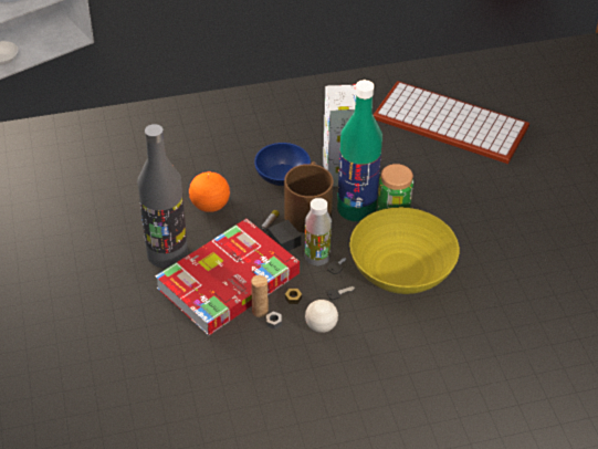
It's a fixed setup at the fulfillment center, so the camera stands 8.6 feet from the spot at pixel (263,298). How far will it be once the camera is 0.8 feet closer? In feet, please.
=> 7.8 feet
